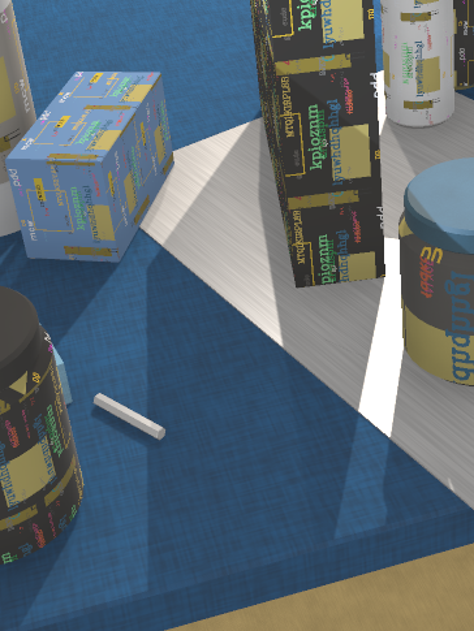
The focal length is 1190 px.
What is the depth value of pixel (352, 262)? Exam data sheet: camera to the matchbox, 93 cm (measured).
73 cm
